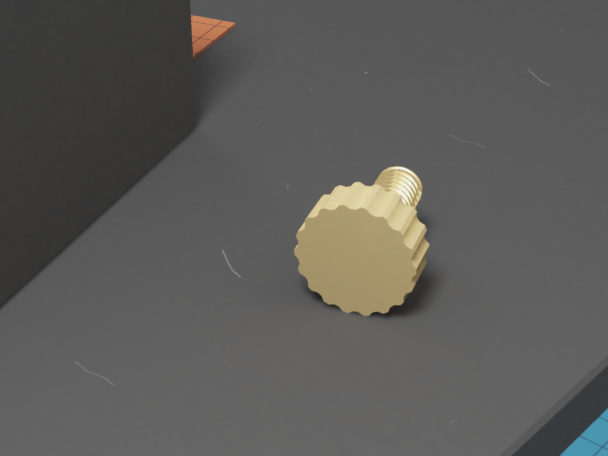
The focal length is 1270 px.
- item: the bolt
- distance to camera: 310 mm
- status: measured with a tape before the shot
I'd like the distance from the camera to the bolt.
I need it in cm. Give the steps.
Depth: about 31.0 cm (from the question)
No estimate is needed, so the answer is 31.0 cm.
